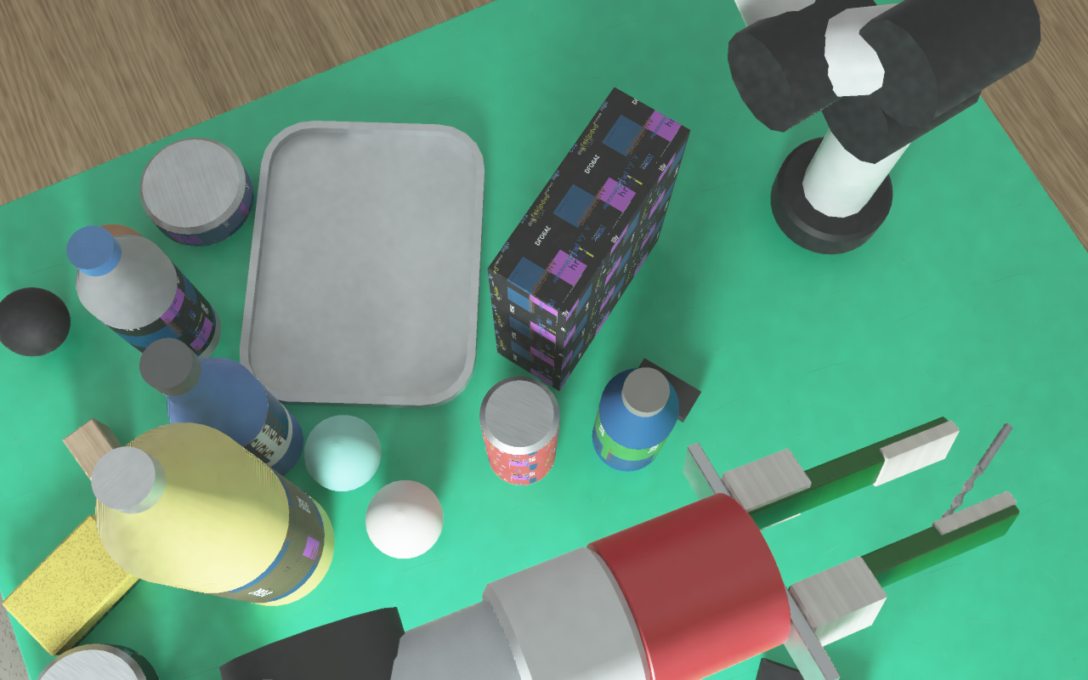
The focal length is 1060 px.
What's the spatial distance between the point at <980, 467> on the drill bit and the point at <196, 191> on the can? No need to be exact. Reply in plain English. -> Just about 63 cm.
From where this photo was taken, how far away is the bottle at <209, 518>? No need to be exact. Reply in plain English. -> Around 55 cm.
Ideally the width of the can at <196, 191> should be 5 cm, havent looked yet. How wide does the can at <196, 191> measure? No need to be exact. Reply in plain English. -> I'd say 9 cm.
